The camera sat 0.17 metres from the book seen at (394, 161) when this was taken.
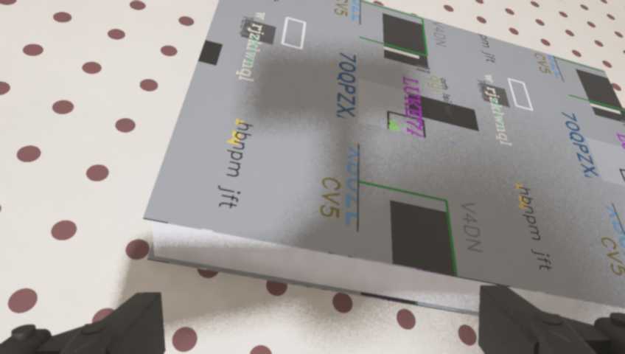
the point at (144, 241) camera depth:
0.159 metres
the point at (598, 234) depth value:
0.177 metres
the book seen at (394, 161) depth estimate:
0.17 metres
